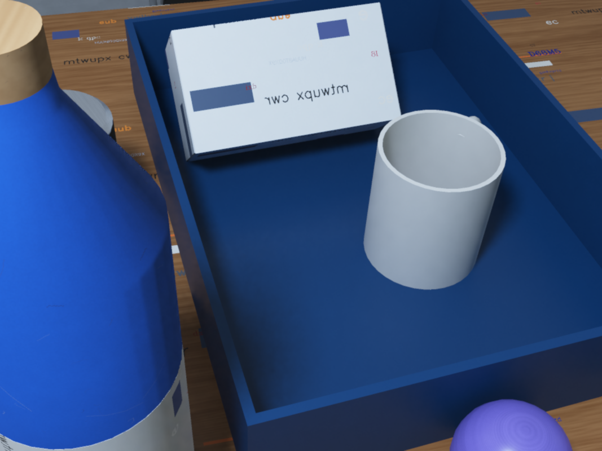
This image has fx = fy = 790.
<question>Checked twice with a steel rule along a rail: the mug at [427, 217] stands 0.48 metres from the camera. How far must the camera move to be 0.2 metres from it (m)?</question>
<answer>Going by the figure you gave, it's 0.28 metres.</answer>
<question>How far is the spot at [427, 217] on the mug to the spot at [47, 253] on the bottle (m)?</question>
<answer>0.297 metres</answer>
